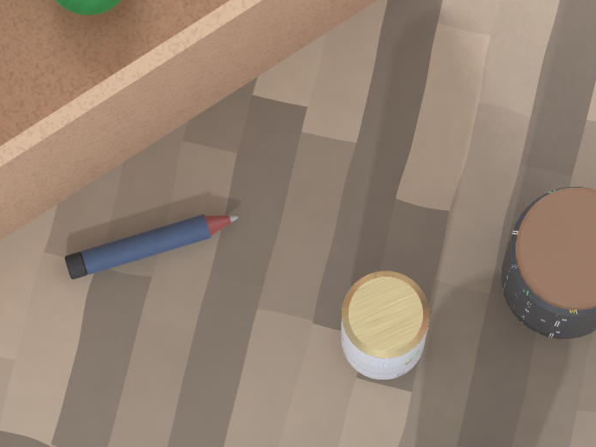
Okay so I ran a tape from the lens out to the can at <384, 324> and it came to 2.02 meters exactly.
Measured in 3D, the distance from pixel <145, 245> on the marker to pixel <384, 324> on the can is 0.18 meters.
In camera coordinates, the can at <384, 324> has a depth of 2.02 meters.
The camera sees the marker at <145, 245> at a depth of 2.13 meters.
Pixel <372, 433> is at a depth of 2.13 meters.
